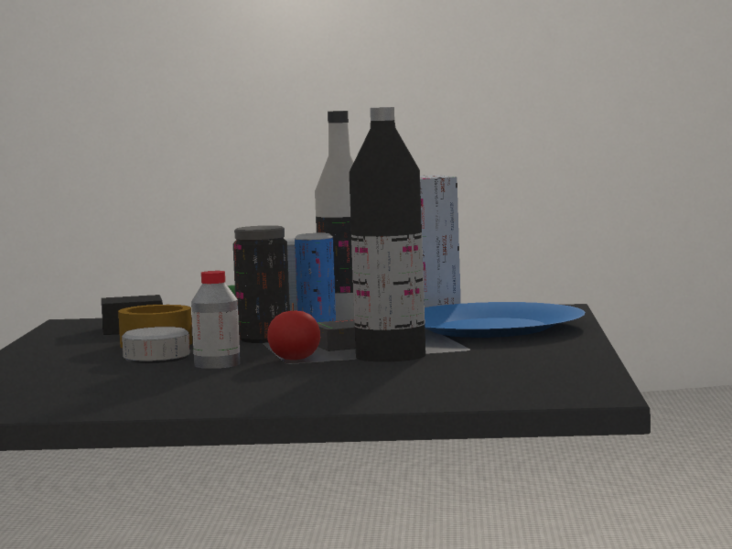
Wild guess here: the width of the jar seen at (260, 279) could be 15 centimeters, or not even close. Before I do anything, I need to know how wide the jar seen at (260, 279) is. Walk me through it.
Depth: about 233.1 cm
Edges: (234, 285), (288, 283)
Span in the image = sqrt((288 - 234)^2 + (285 - 283)^2) = 54 px
Focal length: about 1740 px
True span = depth * span in the image / focal length = 233.1 * 54 / 1740 = 7.2 cm
